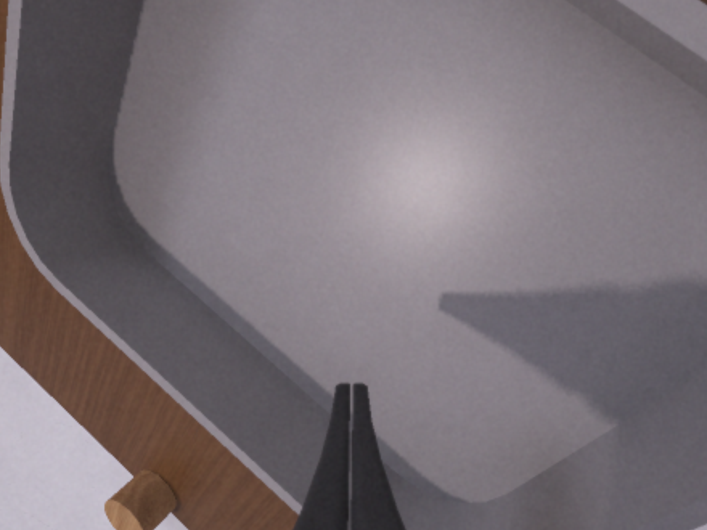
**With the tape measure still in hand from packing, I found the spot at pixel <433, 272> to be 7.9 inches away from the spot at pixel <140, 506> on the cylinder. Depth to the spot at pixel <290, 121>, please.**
Roughly 5.1 inches

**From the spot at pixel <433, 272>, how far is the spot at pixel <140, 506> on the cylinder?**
7.9 inches

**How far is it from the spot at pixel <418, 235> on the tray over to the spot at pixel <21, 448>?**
Roughly 13.4 inches

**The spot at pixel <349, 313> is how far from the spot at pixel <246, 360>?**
Roughly 1.8 inches

